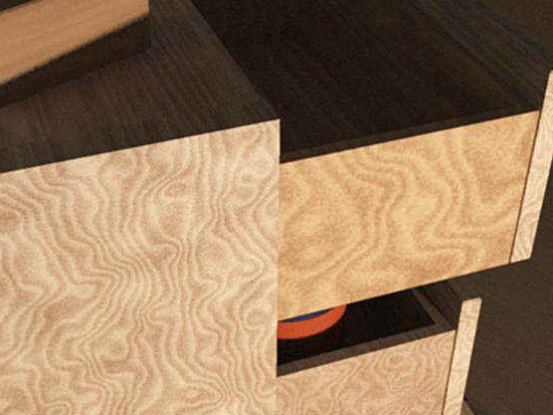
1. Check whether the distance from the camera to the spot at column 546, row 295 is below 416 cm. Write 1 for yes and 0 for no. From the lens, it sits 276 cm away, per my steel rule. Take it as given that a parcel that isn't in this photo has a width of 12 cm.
1
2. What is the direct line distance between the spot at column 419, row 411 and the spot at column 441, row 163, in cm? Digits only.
21
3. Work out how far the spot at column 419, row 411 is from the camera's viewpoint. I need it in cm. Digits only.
68
